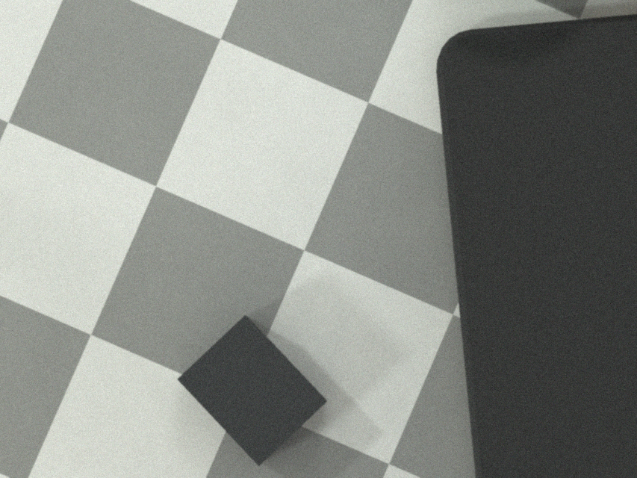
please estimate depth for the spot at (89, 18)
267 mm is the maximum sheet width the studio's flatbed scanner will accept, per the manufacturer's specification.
I'd estimate 593 mm.
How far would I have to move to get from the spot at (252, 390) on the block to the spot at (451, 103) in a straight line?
About 98 mm.
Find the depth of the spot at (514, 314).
Approximately 579 mm.
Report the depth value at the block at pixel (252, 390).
Somewhere near 569 mm.
